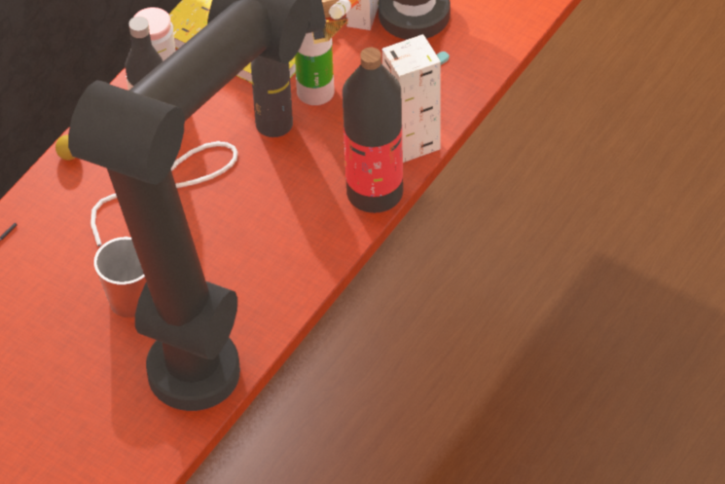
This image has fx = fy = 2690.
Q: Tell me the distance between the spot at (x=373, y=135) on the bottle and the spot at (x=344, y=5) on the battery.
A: 0.2 m
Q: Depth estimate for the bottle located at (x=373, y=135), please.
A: 4 m
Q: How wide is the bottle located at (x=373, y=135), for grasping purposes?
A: 0.09 m
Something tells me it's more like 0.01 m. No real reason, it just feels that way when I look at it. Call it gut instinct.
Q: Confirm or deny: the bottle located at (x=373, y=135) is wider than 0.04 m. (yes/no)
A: Yes
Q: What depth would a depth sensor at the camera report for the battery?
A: 4.03 m
